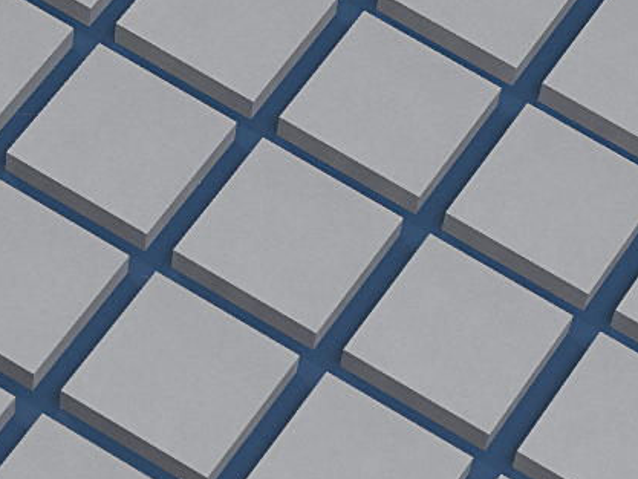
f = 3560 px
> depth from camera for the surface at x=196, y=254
33.7 centimetres.
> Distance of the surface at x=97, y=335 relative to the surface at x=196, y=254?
1.2 centimetres.
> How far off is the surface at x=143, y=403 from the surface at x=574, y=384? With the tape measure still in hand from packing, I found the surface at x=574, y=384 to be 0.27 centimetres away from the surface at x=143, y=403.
That 0.27 centimetres doesn't fit this picture. I'd estimate 4.1 centimetres.
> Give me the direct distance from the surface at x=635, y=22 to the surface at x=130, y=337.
6.4 centimetres.
